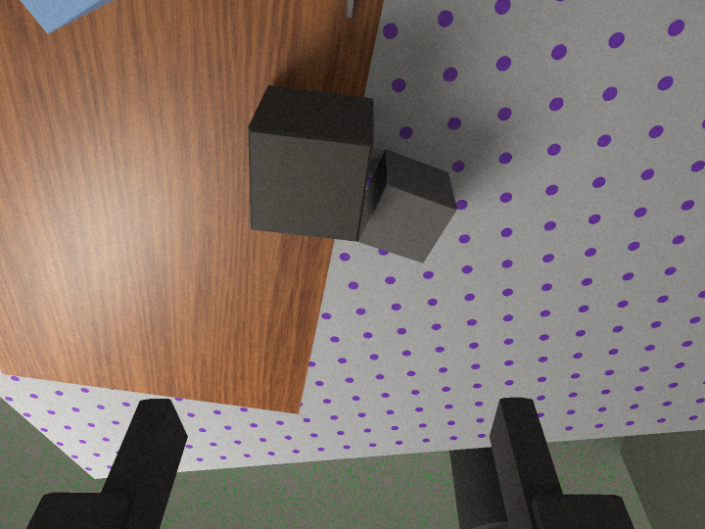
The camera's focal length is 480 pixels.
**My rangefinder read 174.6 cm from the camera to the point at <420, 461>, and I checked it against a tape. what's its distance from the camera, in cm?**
174.6 cm

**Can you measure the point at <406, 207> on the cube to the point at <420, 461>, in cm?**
174.4 cm

